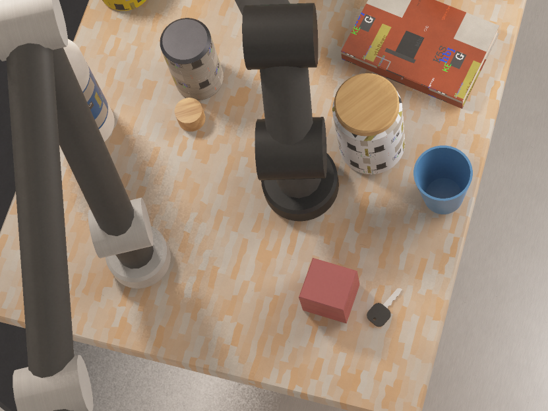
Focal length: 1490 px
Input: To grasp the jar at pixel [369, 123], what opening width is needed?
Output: The span of the jar at pixel [369, 123] from edge to edge is 0.08 m.
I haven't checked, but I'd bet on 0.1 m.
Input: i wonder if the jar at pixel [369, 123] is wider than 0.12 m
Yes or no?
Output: No.
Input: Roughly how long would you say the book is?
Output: The span of the book along its longest direction is 0.18 m.
